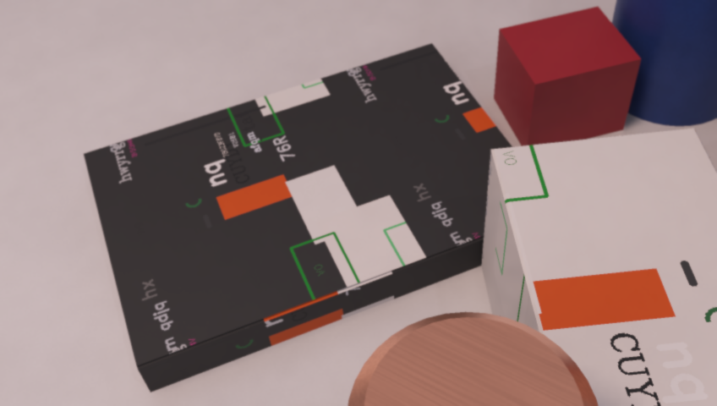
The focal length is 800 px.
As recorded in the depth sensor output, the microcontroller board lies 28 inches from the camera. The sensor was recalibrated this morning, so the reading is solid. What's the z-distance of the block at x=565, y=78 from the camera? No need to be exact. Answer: 14 inches
